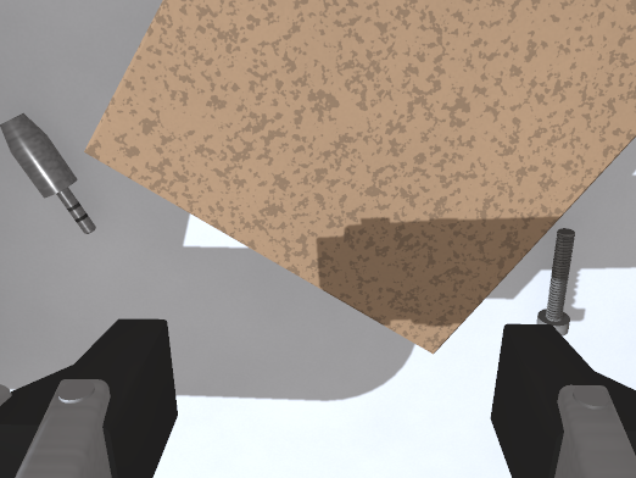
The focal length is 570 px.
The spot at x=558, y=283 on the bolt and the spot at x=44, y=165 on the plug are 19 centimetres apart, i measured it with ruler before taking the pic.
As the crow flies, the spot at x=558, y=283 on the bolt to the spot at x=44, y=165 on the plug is 19 centimetres.
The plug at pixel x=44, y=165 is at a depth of 19.5 centimetres.
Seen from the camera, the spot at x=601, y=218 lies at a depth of 21.4 centimetres.
